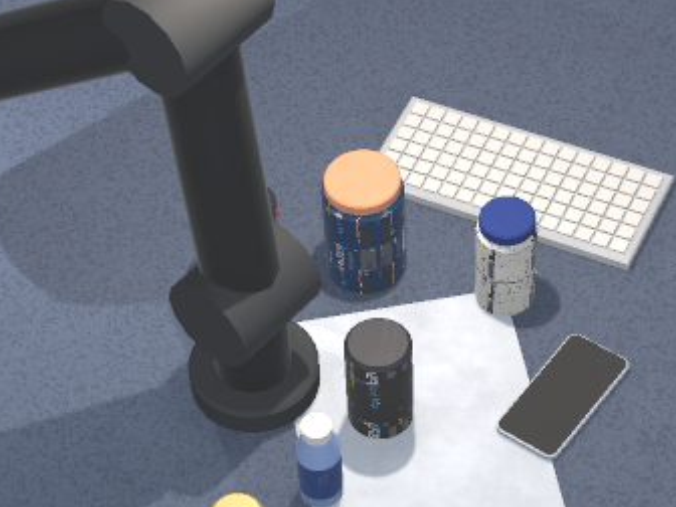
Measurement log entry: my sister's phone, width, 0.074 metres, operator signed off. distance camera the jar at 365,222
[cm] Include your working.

Real size ~ 8.2 cm
Endpoints: (324, 222), (405, 222)
Size in pixels = 405 - 324 = 81 px
Focal length ~ 2320 px
Distance = focal length * real size / size in pixels = 2320 * 8.2 / 81 = 234.9 cm
